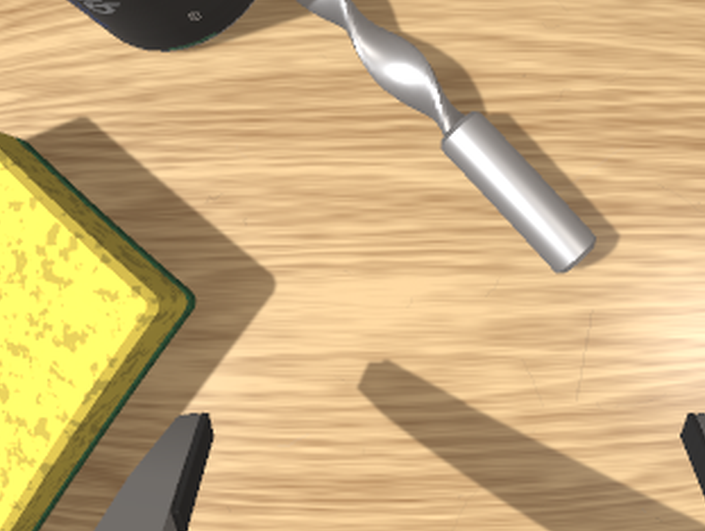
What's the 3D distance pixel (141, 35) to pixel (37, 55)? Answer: Approximately 45 mm.
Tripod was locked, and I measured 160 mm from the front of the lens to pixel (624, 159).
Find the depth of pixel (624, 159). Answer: 160 mm.
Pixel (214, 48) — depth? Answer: Approximately 171 mm.
